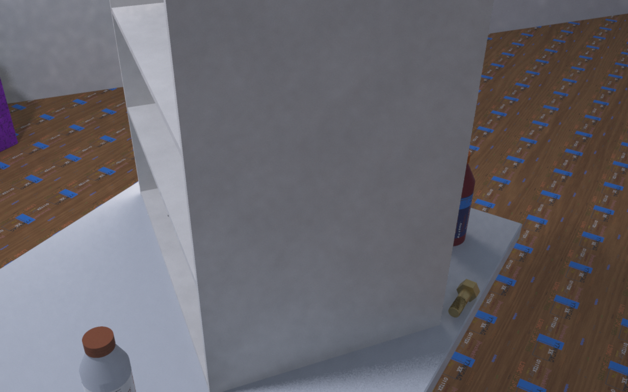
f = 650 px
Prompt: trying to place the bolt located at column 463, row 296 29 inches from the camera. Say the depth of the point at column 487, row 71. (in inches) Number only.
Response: 124.1

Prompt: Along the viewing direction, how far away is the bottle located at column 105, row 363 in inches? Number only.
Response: 25.1

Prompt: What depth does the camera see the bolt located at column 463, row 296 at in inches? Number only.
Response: 33.7

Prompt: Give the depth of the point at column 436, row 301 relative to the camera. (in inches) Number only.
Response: 32

